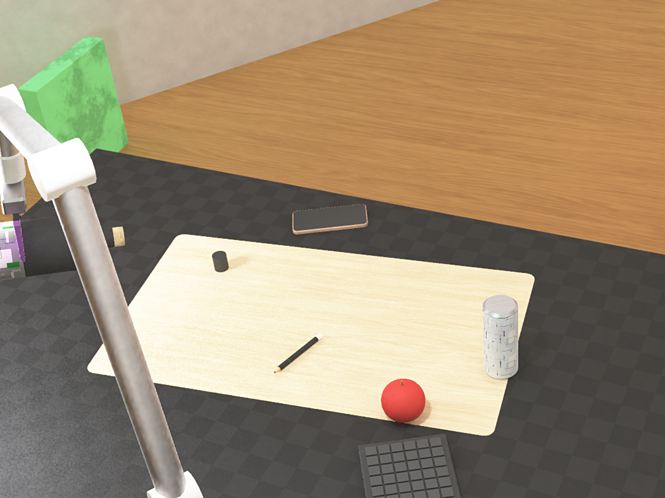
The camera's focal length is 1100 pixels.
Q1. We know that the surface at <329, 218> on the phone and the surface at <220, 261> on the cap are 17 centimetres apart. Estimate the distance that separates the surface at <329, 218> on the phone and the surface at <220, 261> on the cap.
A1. 17 centimetres

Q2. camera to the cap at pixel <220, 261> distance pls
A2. 143.6 centimetres

